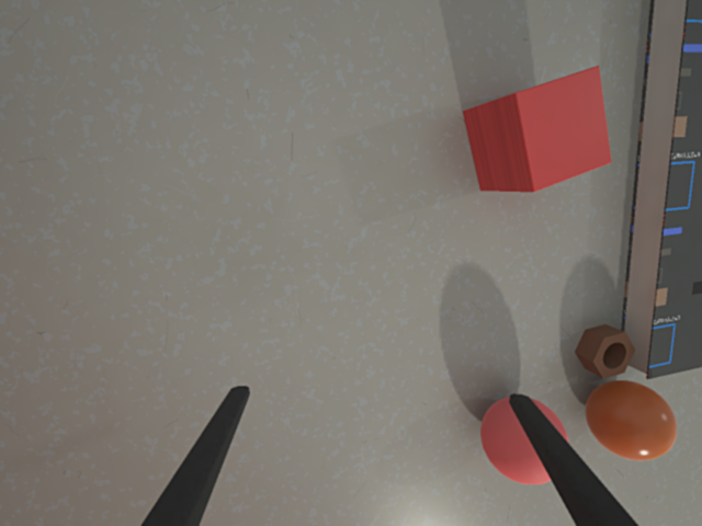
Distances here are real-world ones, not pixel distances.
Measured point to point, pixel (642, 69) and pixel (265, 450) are 28cm apart.
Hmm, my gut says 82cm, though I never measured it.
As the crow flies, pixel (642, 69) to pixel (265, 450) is 28cm.
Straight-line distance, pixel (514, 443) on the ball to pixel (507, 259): 9cm.
